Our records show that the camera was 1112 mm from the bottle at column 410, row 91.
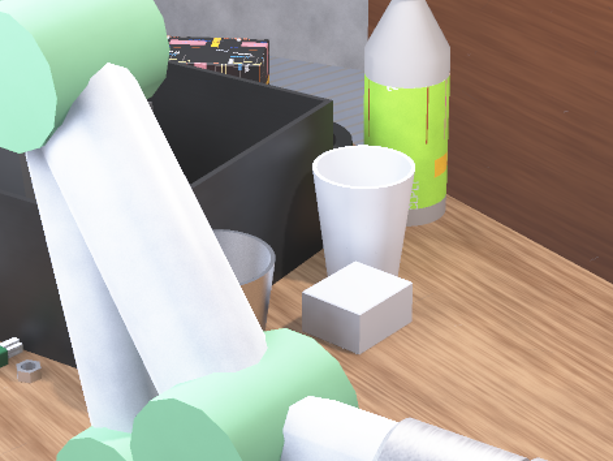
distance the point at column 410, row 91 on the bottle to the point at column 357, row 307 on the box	157 mm.
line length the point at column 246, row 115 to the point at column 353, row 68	1878 mm.
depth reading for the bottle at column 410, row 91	1112 mm.
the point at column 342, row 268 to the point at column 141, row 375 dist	321 mm.
